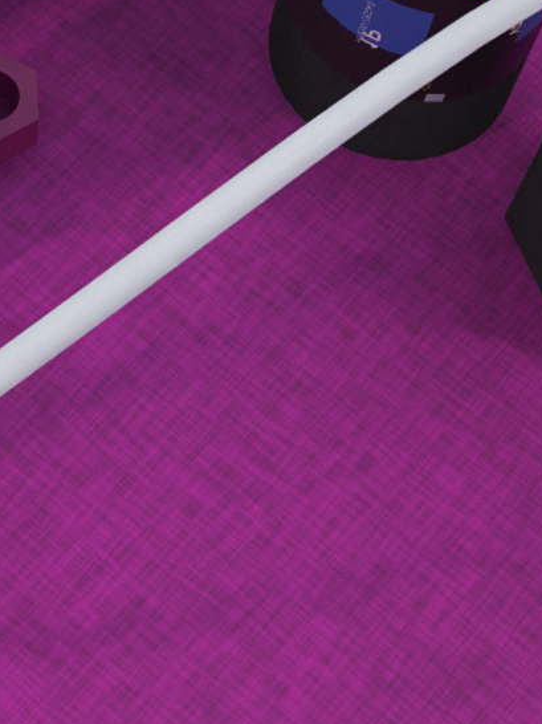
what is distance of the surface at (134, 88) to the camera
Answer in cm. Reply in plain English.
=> The depth of the surface at (134, 88) is 71 cm.
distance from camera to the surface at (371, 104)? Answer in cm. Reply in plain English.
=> In camera coordinates, the surface at (371, 104) has a depth of 39.8 cm.
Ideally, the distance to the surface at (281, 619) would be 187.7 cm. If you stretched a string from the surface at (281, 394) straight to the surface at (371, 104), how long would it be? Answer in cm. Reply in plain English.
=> Straight-line distance, the surface at (281, 394) to the surface at (371, 104): 28.1 cm.
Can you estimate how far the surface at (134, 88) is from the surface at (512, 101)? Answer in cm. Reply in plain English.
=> Measured in 3D, the distance from the surface at (512, 101) to the surface at (134, 88) is 13.2 cm.
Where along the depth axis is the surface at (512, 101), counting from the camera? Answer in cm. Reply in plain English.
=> Measured from the camera, the surface at (512, 101) is 72.7 cm away.
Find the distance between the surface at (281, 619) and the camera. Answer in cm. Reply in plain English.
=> Along the camera's viewing axis, the surface at (281, 619) is 64.2 cm out.
